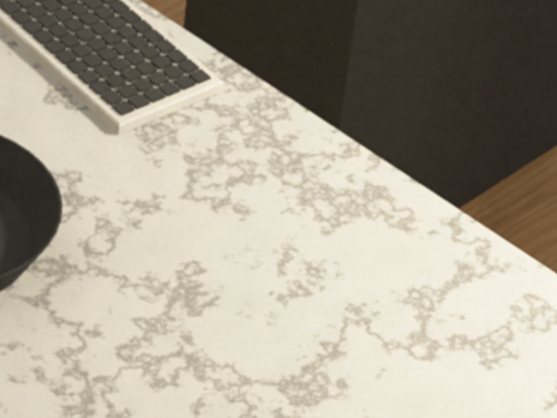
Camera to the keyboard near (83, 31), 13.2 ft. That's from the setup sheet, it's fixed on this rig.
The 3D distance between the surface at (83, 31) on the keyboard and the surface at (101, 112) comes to 0.5 ft.
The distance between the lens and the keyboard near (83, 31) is 13.2 ft.
